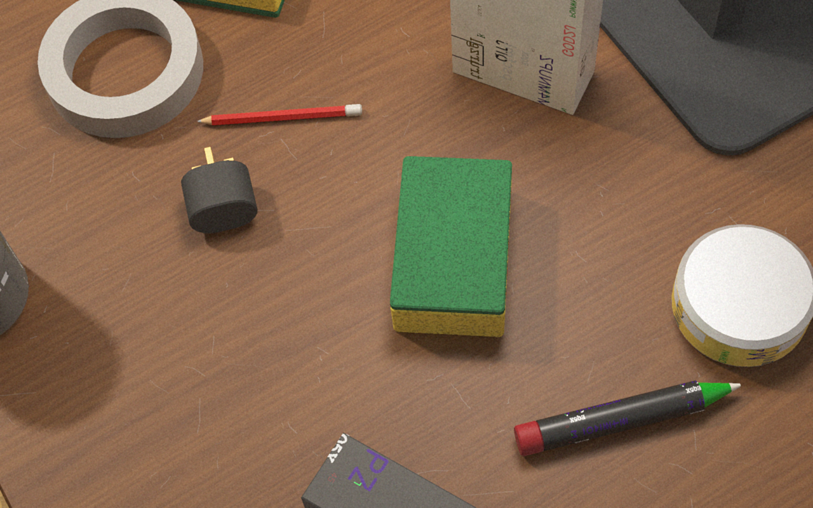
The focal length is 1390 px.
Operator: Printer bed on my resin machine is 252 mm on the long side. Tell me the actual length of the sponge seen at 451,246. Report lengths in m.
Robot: The span of the sponge seen at 451,246 along its longest direction is 0.113 metres.
